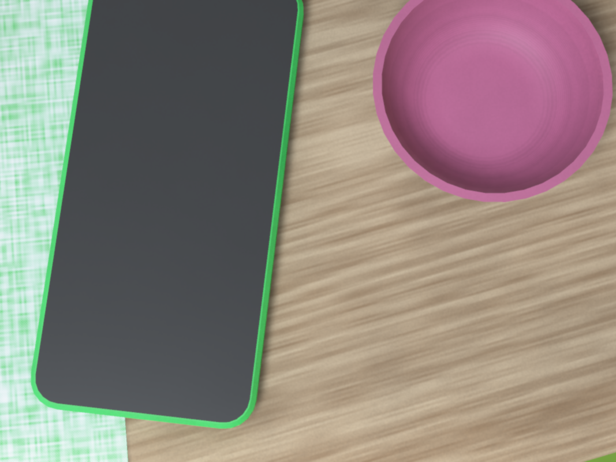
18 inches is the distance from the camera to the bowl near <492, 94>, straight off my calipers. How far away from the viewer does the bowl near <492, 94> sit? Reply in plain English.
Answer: Measured from the camera, the bowl near <492, 94> is 18 inches away.
